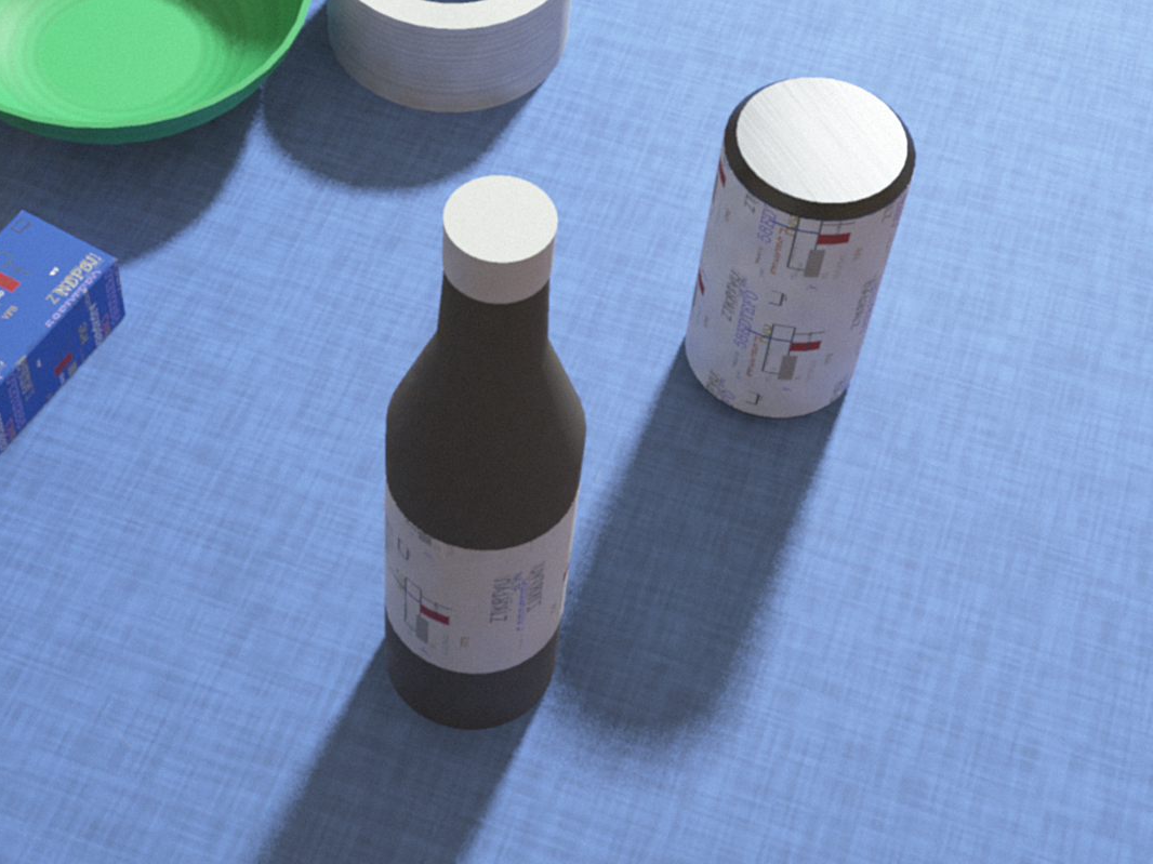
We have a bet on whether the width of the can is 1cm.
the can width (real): 6.4cm
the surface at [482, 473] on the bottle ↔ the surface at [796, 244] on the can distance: 17.4cm
